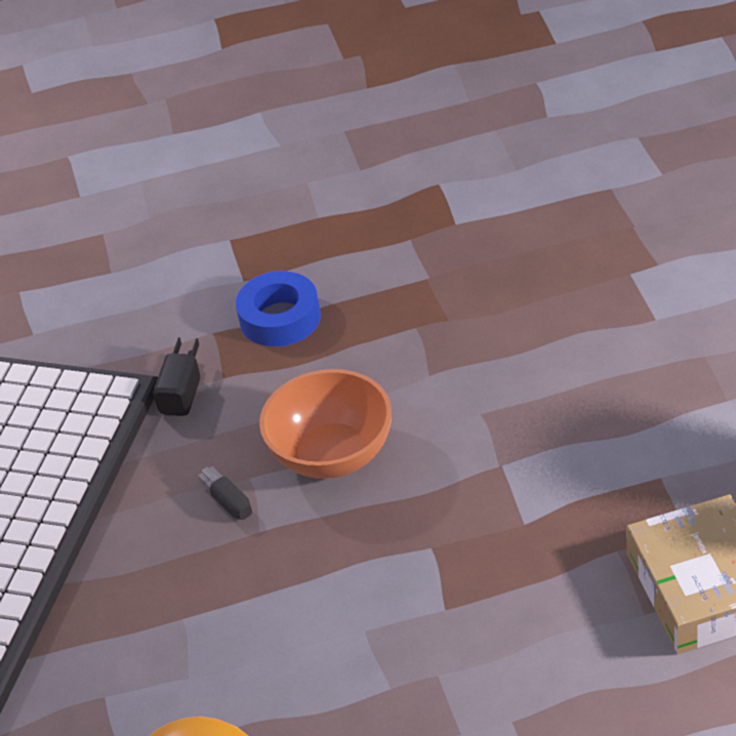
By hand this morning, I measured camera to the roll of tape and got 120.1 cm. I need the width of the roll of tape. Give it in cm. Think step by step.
Distance ≈ 120.1 cm (as stated)
Endpoints: (238, 317), (318, 299)
Size in pixels = √((318 − 238)² + (317 − 299)²) = 82 px
Focal length ≈ 1960 px
Physical size = distance × size in pixels ÷ focal length = 120.1 × 82 ÷ 1960 = 5.0 cm
